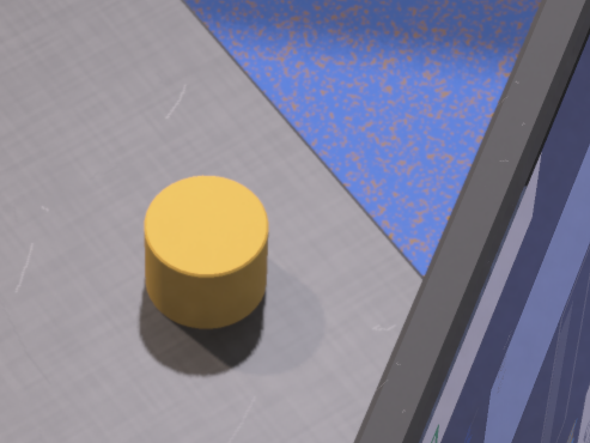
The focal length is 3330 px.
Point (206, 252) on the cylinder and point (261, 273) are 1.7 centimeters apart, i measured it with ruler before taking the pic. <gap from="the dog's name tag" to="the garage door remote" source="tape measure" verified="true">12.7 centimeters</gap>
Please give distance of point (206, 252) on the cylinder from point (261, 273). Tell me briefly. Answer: 1.7 centimeters
